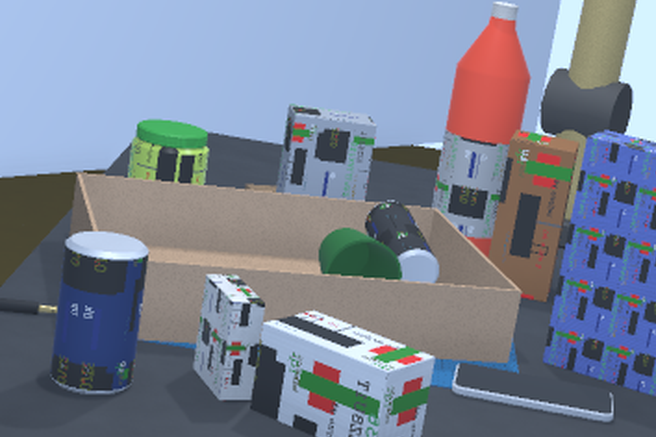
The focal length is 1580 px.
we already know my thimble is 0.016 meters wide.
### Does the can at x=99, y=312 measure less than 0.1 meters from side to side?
yep

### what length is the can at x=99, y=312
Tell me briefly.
Approximately 0.13 meters.

